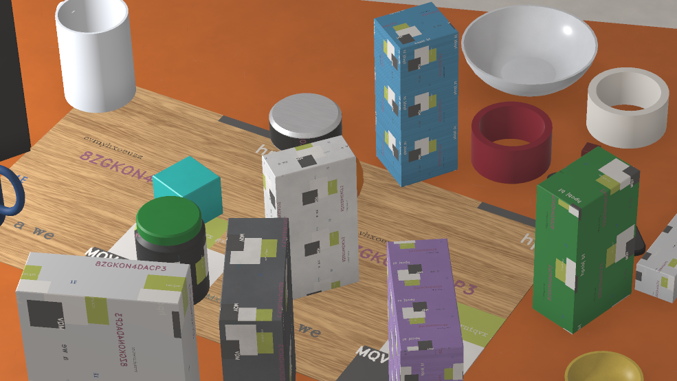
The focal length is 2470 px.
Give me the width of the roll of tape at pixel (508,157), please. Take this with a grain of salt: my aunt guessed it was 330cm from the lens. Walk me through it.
Depth ≈ 282.1 cm
Endpoints: (471, 142), (551, 142)
Span in the image = 551 - 471 = 80 px
Actual span = depth * span in the image / focal length = 282.1 * 80 / 2470 = 9.1 cm
